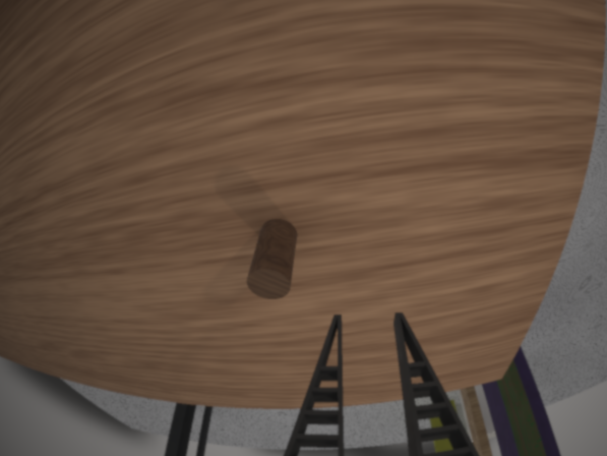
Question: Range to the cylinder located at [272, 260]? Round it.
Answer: Roughly 0.2 metres.

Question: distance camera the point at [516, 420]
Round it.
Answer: Roughly 0.97 metres.

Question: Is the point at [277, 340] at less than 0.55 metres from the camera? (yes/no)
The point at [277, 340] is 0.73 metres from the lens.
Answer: No.

